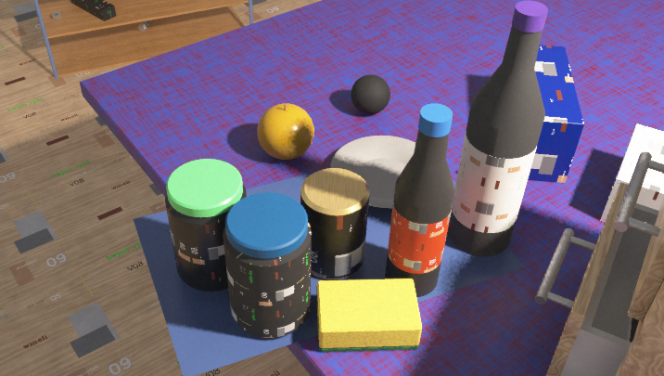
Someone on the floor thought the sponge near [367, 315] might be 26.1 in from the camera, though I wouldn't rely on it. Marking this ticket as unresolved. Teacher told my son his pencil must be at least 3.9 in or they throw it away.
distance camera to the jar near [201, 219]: 28.9 in.
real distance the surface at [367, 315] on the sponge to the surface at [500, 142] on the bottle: 8.7 in.
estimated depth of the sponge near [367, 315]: 29.4 in.
